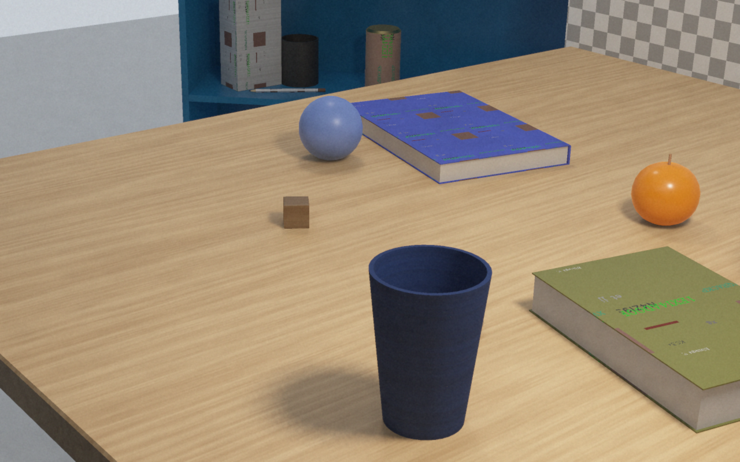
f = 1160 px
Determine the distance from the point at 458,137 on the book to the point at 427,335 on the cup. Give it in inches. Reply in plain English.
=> Measured in 3D, the distance from the point at 458,137 on the book to the point at 427,335 on the cup is 22.4 inches.
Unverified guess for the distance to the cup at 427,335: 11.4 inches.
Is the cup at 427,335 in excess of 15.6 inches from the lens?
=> Yes
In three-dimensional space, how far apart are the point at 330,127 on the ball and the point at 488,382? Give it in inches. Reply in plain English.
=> The straight-line distance between the point at 330,127 on the ball and the point at 488,382 is 17.8 inches.
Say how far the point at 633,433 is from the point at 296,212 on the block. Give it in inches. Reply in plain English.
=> The point at 296,212 on the block and the point at 633,433 are 15.9 inches apart.
